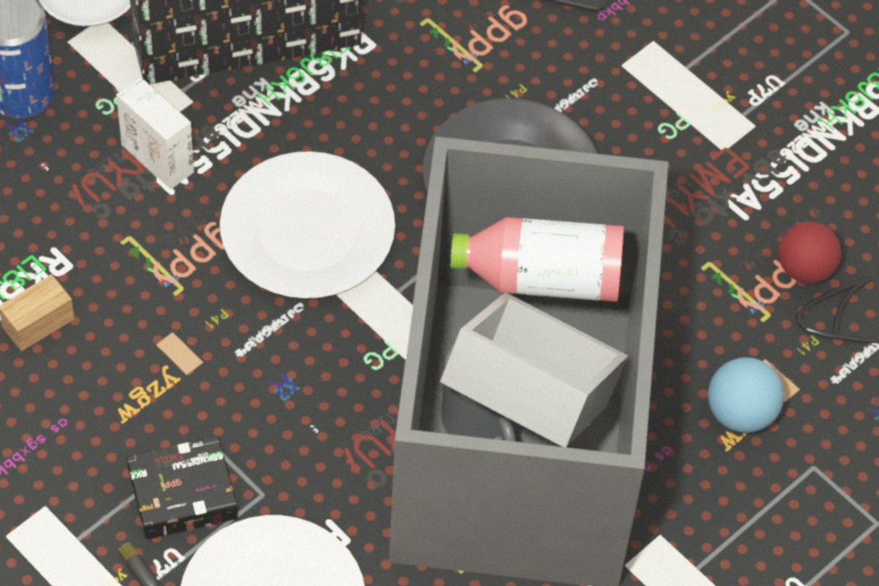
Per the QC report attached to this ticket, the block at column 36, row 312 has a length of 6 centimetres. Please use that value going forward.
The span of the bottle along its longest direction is 13 centimetres.
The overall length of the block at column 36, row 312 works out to 6 centimetres.
